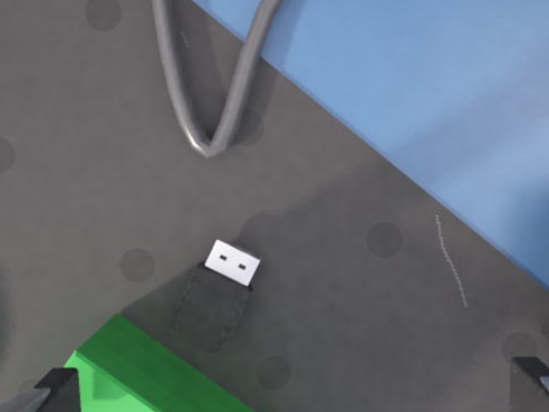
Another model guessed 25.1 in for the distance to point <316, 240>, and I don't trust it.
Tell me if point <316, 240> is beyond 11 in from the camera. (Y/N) N.
